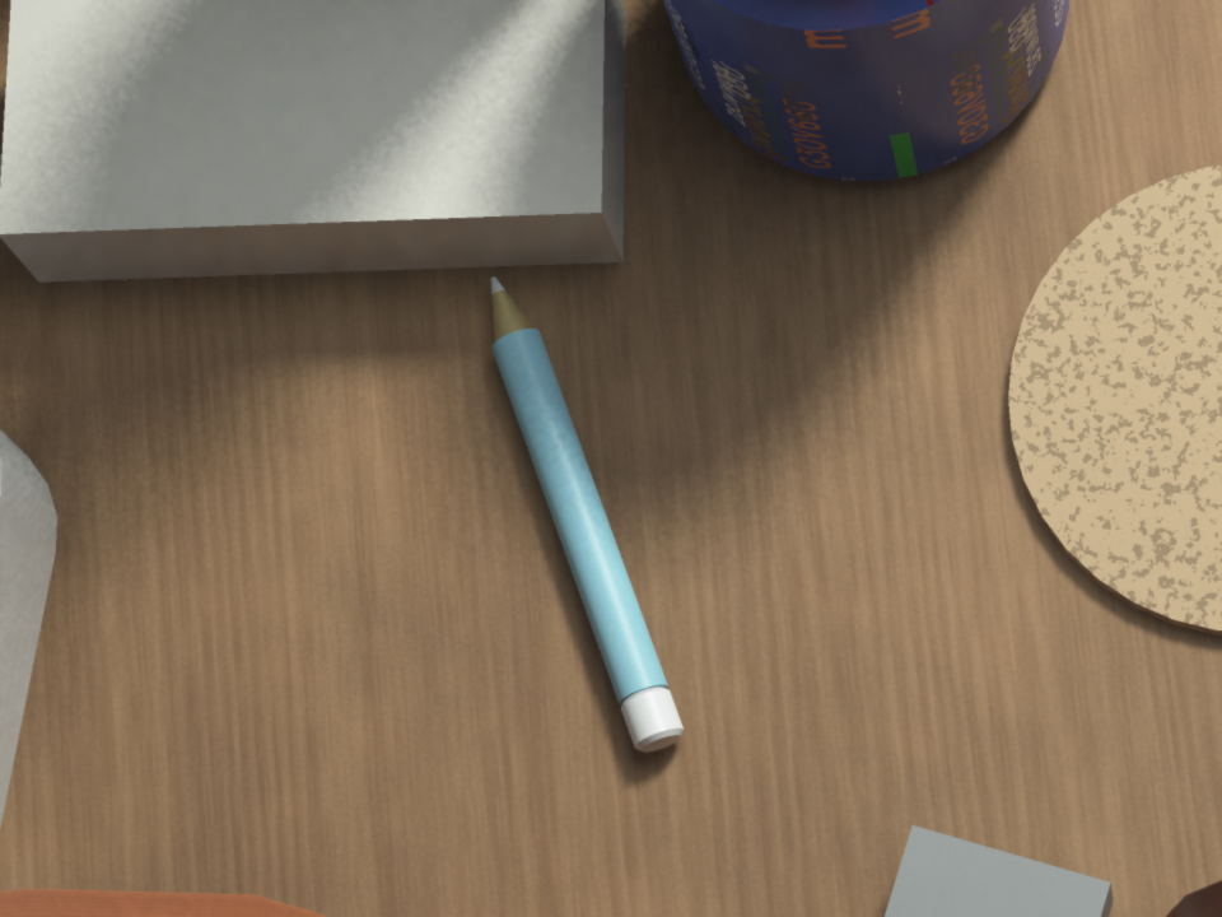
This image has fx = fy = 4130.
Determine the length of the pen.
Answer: 10.2cm.
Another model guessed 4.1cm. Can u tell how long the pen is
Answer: 10.2cm.
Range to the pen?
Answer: 79.8cm.
